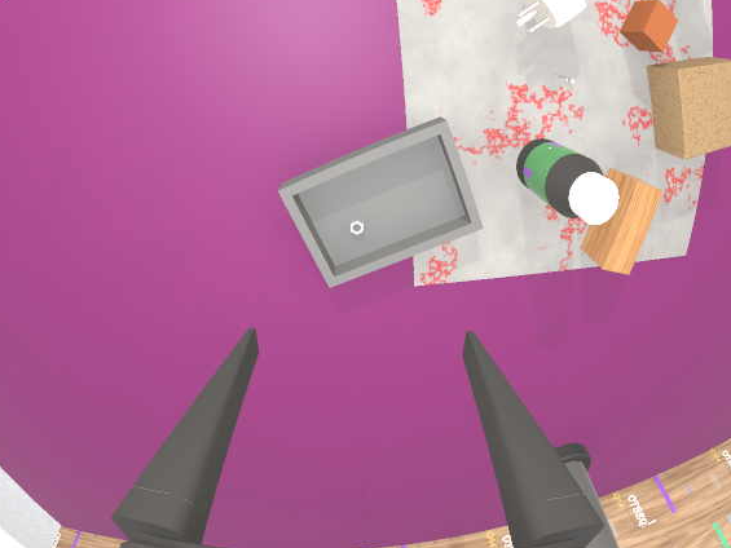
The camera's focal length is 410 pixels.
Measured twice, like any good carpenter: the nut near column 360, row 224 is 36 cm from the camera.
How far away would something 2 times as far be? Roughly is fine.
That comes to 72 cm.
